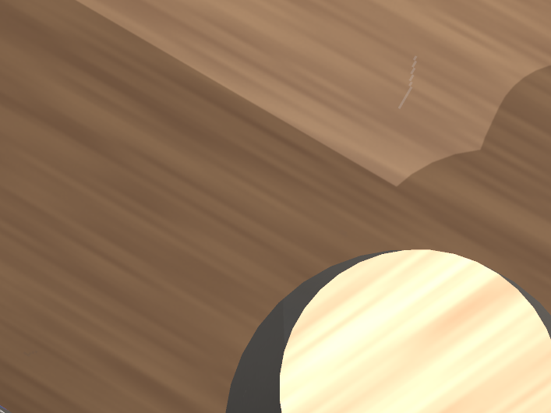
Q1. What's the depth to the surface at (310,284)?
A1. 27.2 cm

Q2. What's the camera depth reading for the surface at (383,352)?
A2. 18 cm

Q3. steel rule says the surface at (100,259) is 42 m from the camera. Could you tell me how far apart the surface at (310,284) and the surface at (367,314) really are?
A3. 9.1 cm

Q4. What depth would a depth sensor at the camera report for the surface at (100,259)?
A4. Roughly 42 cm. The 42 m figure must have the wrong number or unit.

